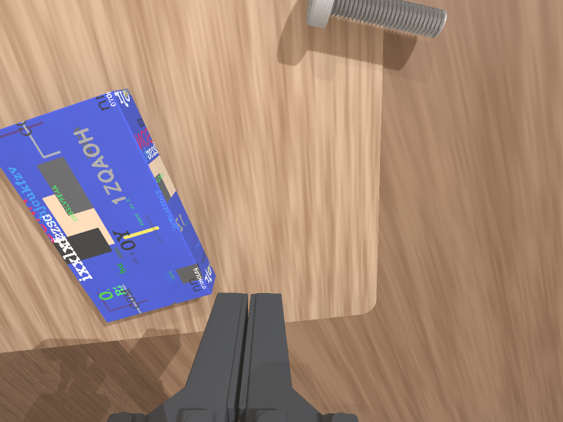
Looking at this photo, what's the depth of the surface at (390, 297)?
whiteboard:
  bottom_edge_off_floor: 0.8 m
0.23 m.
